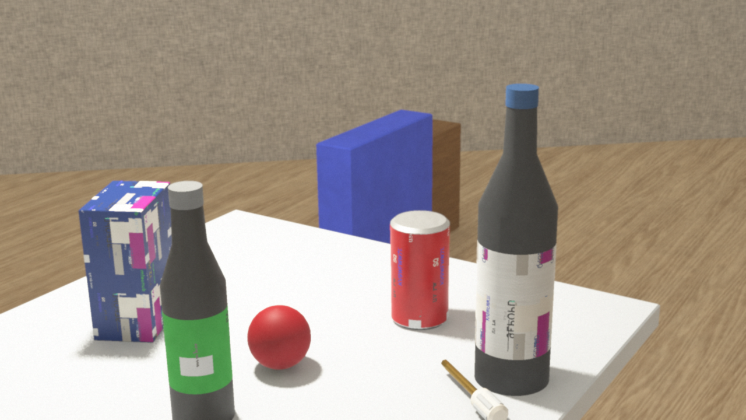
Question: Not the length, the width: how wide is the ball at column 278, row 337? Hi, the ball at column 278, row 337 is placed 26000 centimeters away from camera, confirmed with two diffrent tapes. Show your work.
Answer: 26000 centimeters can't be right, so I'll go by the picture.
Depth: about 101.4 cm
Edges: (247, 337), (310, 337)
Apparent size = 310 - 247 = 63 px
Focal length: about 990 px
True size = depth * apparent size / focal length = 101.4 * 63 / 990 = 6.5 cm
